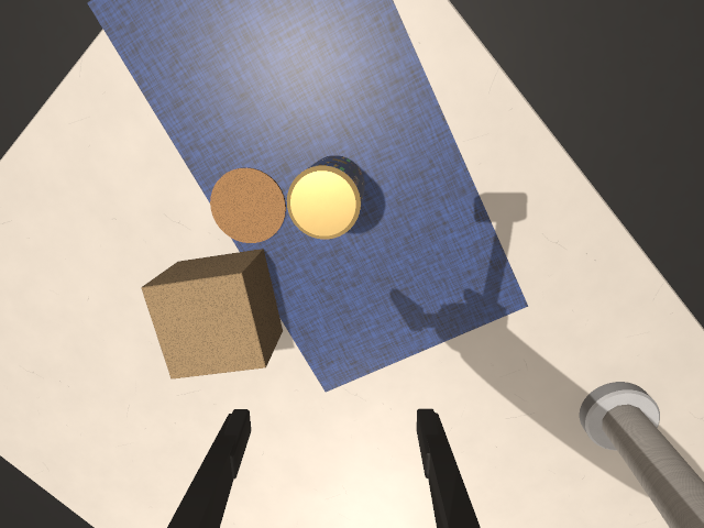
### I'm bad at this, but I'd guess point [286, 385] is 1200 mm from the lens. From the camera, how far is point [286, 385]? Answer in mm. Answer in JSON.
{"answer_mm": 599}

